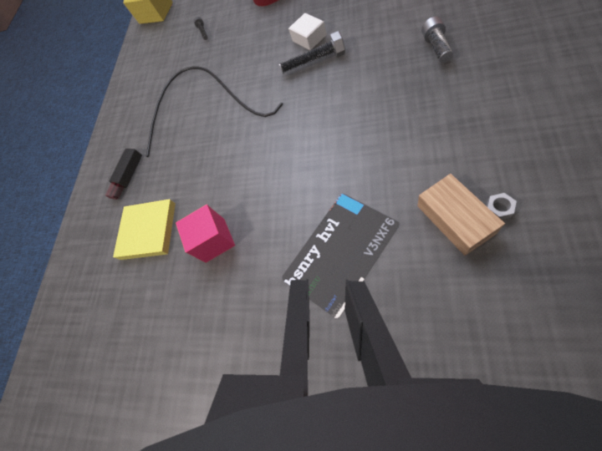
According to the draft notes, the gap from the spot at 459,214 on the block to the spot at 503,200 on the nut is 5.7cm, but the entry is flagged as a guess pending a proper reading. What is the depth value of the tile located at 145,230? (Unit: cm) Roughly 29.7cm from the viewpoint.
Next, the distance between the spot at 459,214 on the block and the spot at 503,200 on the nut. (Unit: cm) About 3.8cm apart.
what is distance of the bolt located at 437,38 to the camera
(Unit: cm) Depth: 28.3cm.
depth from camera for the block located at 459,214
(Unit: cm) Around 21.7cm.
